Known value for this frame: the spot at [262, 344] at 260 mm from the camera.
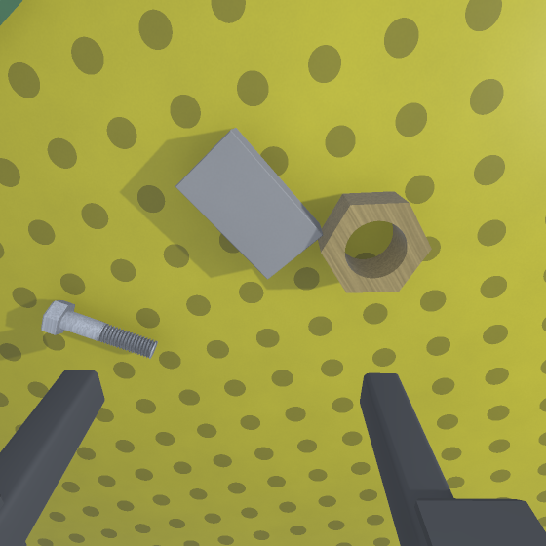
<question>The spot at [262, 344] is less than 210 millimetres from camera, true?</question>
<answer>nope</answer>
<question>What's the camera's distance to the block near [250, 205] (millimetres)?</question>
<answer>192 millimetres</answer>
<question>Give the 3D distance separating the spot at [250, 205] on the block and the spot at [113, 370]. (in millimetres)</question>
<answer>181 millimetres</answer>
